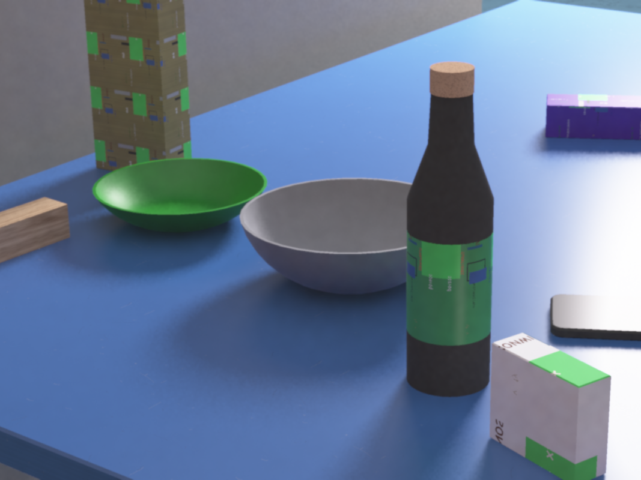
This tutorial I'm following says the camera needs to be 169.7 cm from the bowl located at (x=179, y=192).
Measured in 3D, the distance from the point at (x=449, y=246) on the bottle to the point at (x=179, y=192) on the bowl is 49.5 cm.
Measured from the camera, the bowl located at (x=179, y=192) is 146.6 cm away.
